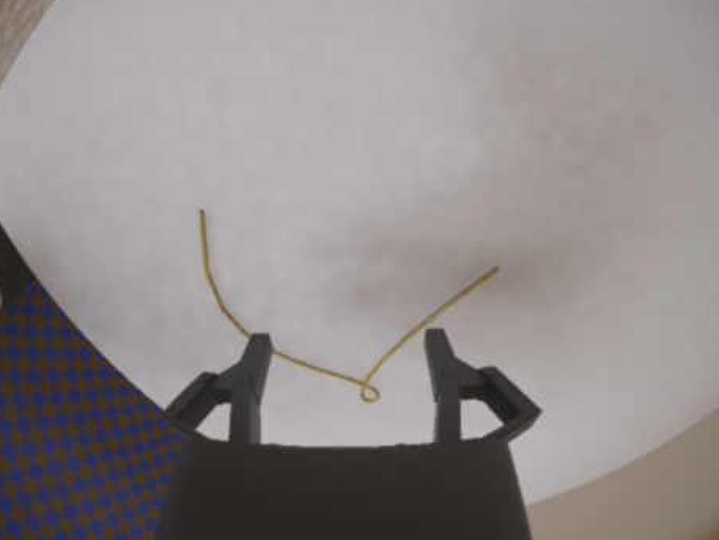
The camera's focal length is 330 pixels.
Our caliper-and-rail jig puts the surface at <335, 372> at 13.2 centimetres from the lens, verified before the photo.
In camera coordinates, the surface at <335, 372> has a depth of 13.2 centimetres.
